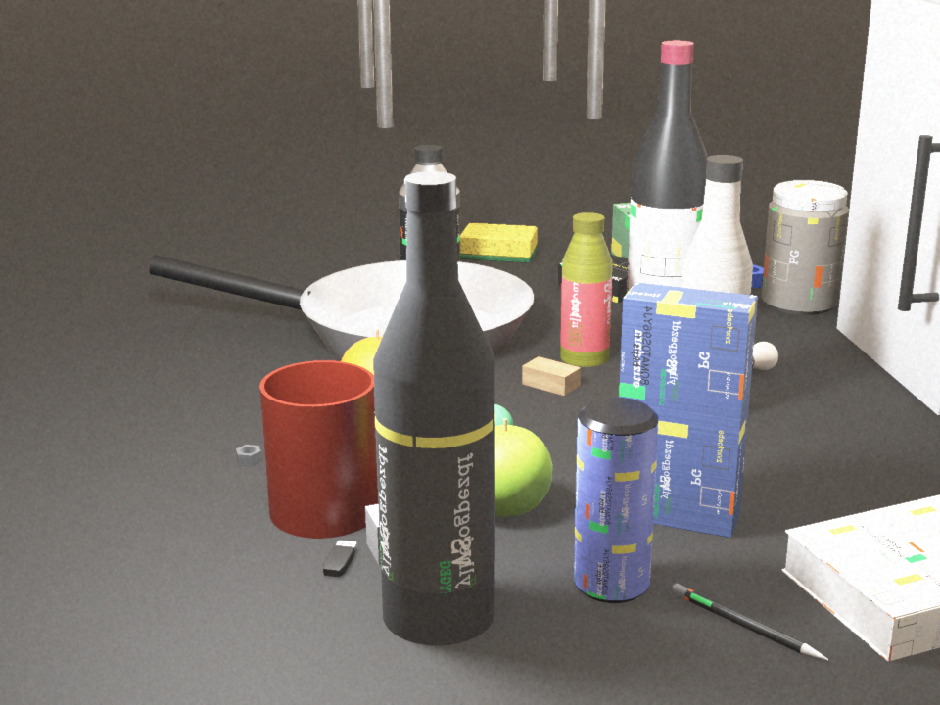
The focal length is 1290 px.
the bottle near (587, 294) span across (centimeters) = 4.7
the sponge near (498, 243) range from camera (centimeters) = 156.1
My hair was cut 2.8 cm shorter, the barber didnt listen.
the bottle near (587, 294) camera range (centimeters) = 123.5
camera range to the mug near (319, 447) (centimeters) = 93.5
